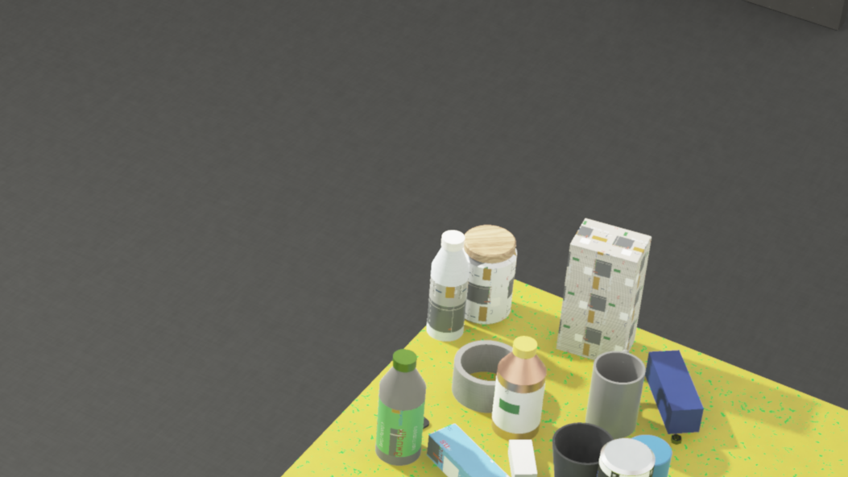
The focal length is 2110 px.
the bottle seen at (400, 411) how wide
around 0.06 metres
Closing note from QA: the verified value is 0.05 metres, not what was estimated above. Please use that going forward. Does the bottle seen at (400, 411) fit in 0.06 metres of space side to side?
yep
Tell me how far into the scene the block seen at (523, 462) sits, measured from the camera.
around 2.32 metres
